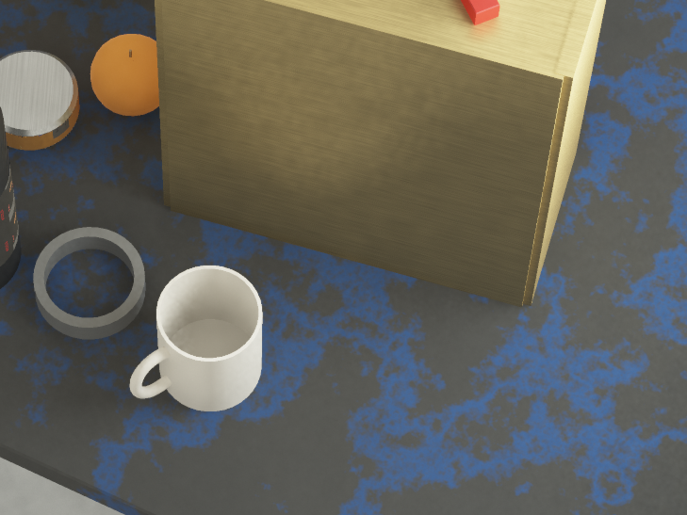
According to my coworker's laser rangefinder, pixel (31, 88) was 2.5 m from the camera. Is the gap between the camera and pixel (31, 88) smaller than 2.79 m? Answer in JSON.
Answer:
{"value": true}
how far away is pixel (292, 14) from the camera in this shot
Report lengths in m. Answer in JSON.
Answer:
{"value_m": 2.18}
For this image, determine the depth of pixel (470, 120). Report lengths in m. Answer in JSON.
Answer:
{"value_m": 2.23}
